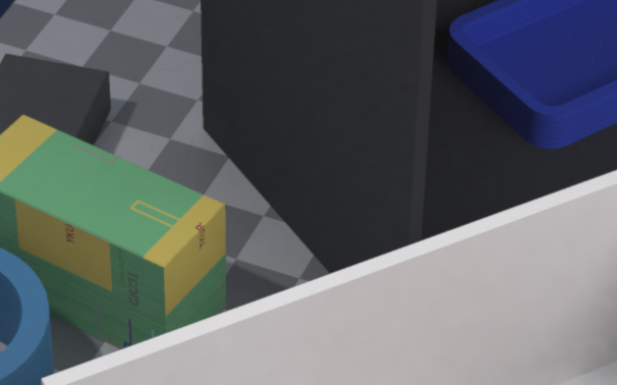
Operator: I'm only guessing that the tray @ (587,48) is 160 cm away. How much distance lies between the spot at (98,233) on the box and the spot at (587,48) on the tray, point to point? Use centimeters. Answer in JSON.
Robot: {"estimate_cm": 32.1}
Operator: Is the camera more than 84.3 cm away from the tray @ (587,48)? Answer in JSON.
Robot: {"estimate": true}
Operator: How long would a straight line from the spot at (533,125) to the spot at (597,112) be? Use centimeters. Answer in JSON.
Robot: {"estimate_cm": 3.4}
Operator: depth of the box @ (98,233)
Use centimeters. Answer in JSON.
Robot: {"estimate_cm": 107.6}
